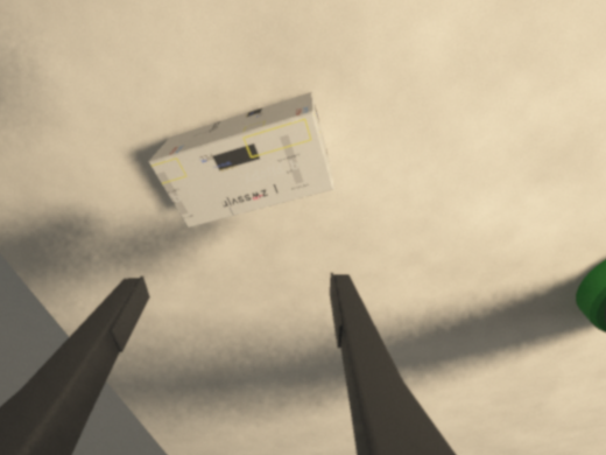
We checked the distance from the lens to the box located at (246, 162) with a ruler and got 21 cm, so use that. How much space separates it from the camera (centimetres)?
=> 21 cm.
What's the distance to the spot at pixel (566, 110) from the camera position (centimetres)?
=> 23.7 cm.
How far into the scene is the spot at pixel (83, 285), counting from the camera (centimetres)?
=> 33.1 cm.
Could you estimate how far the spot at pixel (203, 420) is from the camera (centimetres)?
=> 48.7 cm.
